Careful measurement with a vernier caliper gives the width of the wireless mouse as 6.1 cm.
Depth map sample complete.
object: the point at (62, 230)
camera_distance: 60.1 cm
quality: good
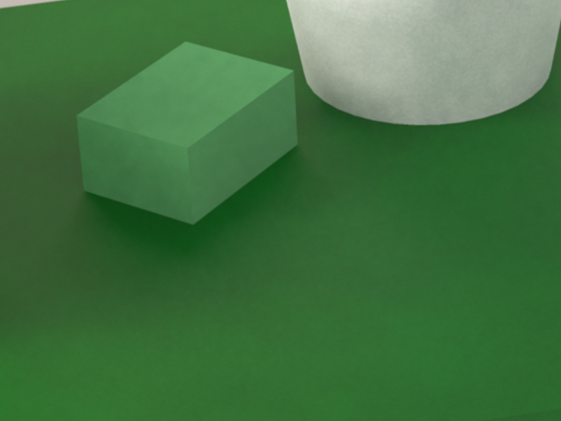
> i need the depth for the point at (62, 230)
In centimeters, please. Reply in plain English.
It's 60.1 cm away.
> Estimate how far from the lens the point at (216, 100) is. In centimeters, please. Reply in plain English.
The camera is 61 cm from the point at (216, 100).
